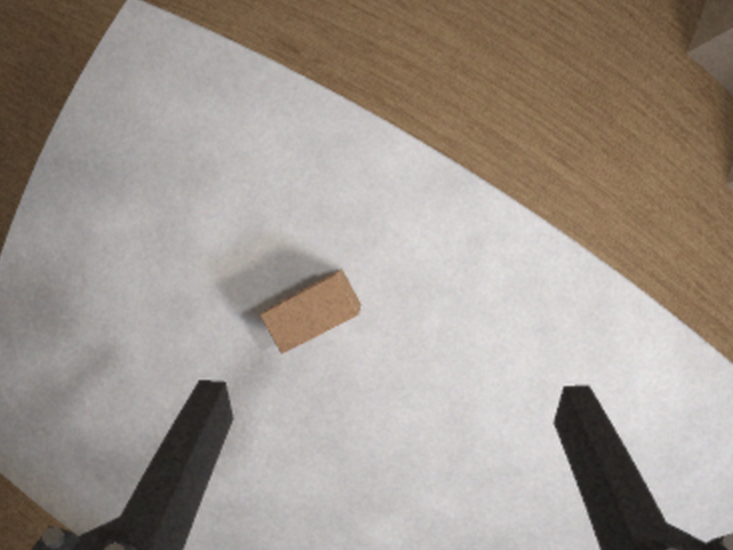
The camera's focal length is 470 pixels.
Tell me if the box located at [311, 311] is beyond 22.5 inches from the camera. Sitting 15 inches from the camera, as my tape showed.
No.
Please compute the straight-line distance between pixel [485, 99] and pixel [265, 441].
About 47.2 inches.
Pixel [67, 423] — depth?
About 18.1 inches.
